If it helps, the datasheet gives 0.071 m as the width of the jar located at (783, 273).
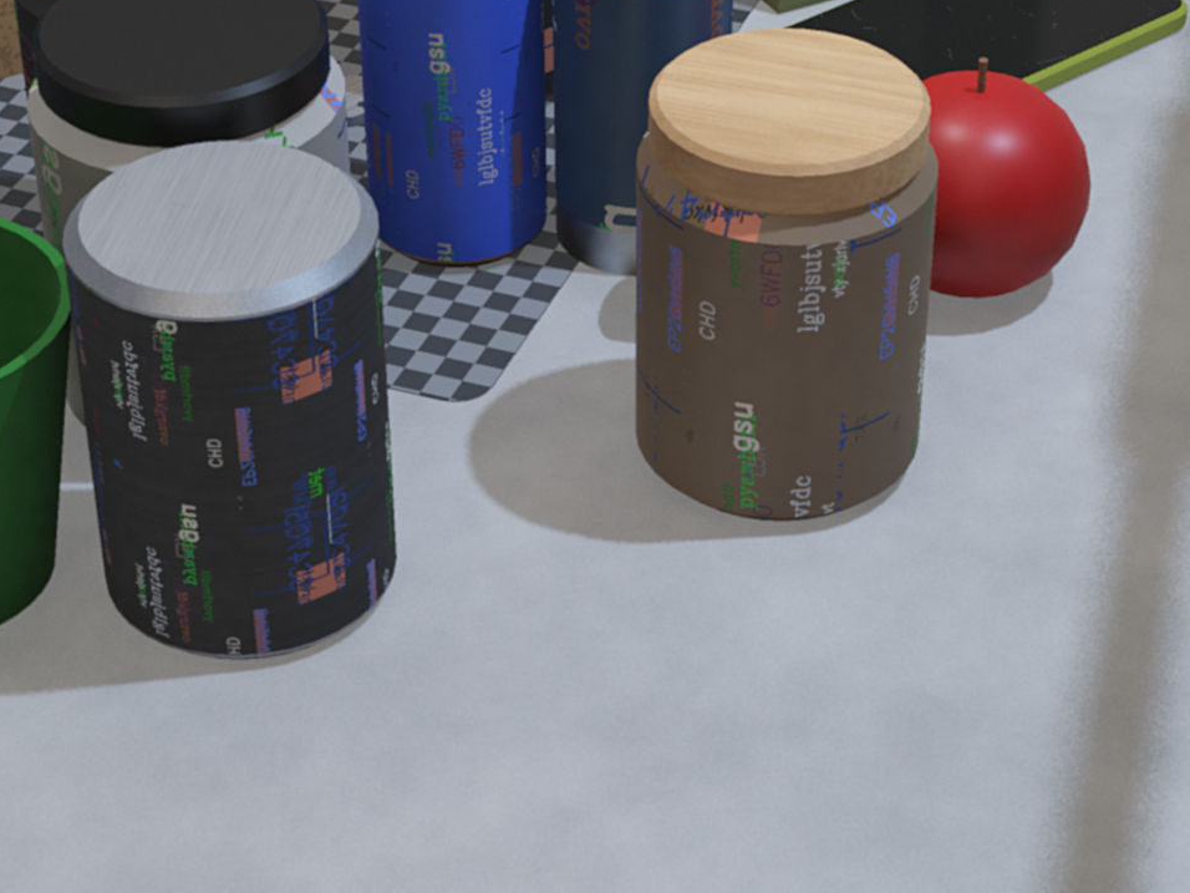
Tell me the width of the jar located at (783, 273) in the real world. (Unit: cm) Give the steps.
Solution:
True size = 7.1 cm (your figure)
Answer: 7.1 cm
